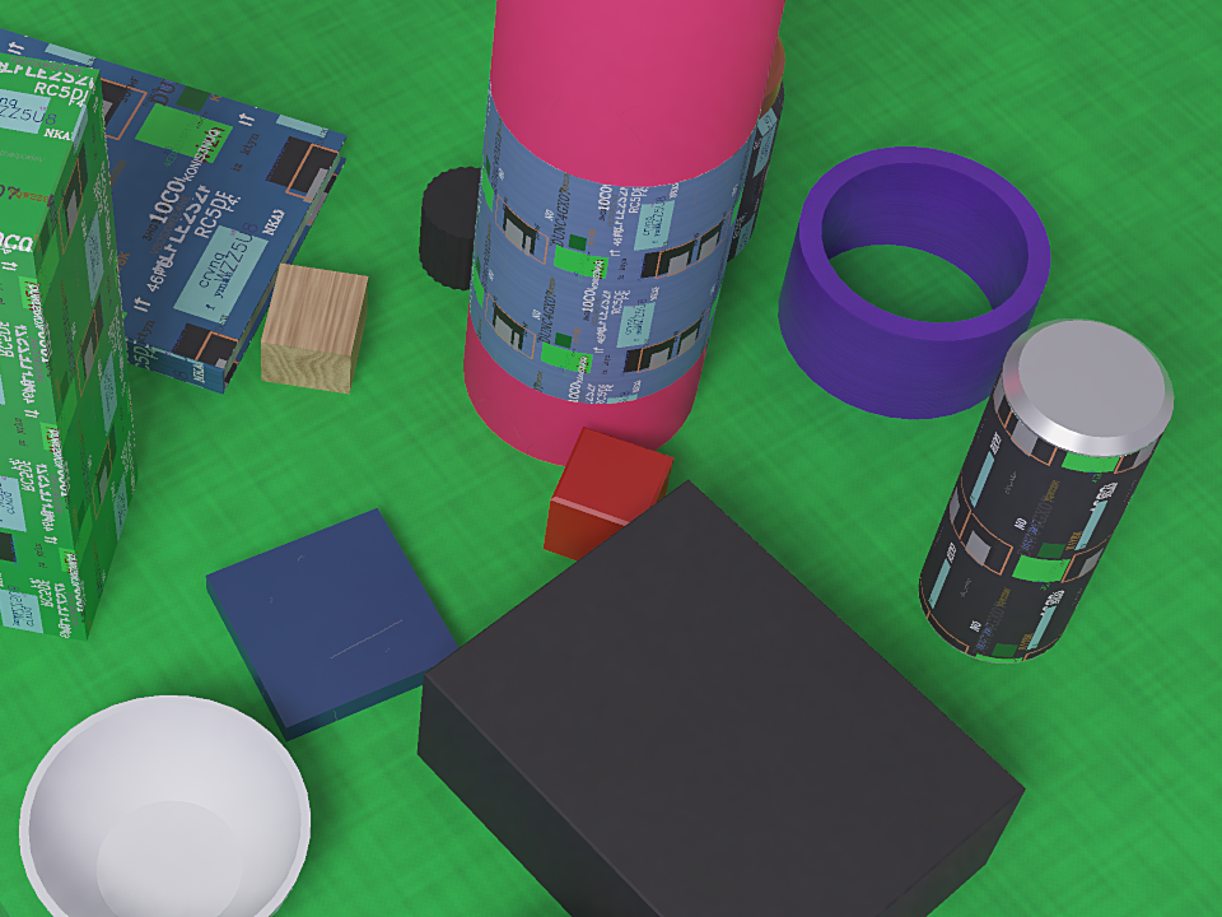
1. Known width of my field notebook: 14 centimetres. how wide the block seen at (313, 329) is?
3.5 centimetres.
